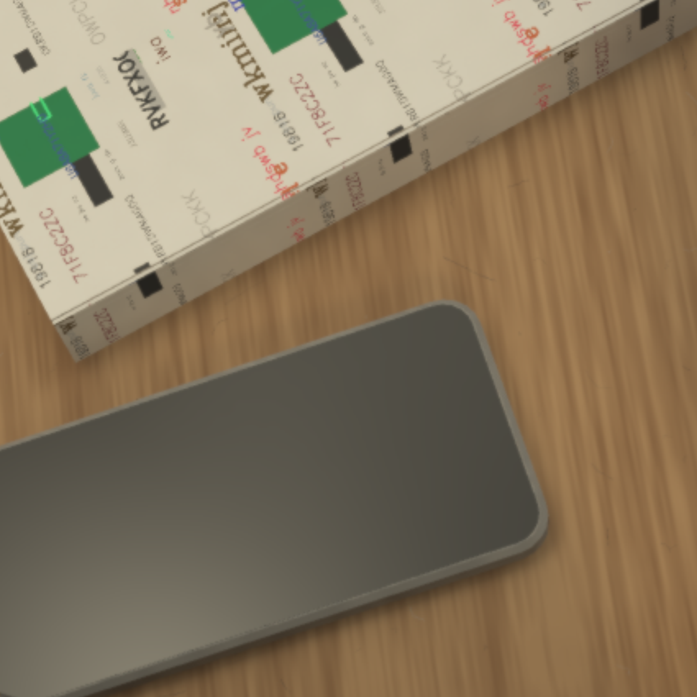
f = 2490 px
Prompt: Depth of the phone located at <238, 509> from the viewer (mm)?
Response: Approx. 593mm.

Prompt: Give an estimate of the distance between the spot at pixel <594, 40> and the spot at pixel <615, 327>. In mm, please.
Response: Approx. 71mm.

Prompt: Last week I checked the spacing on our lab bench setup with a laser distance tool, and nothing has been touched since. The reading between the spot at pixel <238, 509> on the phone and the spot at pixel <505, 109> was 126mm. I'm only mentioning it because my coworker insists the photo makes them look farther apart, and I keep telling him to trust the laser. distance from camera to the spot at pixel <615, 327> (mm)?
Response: Approx. 629mm.

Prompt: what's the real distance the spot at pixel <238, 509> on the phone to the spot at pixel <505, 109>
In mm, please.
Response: 126mm.

